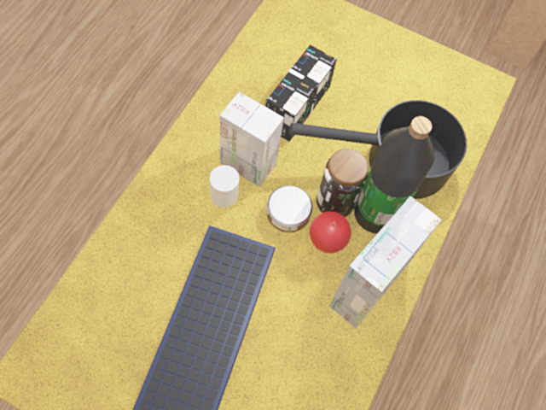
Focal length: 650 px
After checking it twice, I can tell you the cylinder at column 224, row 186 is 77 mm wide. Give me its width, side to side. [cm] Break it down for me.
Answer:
True size = 7.7 cm (as stated)
There's nothing to calculate: the width is 7.7 cm.
